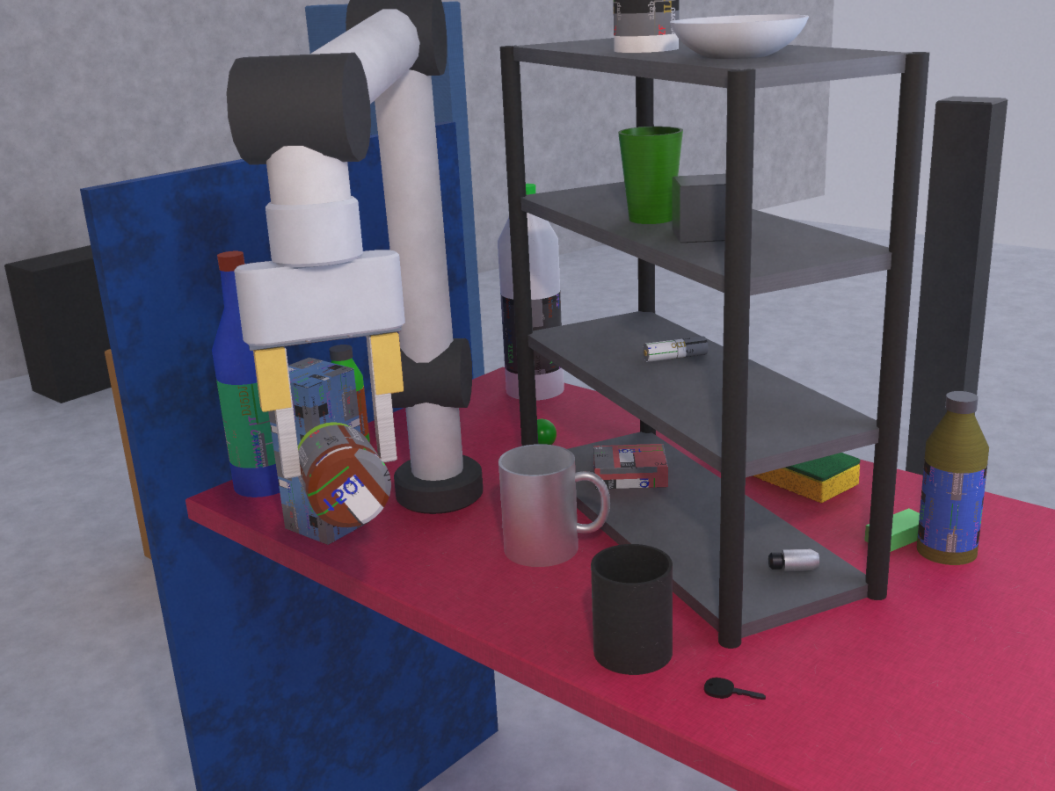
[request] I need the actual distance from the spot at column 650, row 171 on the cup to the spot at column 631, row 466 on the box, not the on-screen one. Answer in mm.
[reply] 373
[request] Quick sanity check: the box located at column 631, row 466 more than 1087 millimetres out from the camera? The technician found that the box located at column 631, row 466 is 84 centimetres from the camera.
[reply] No
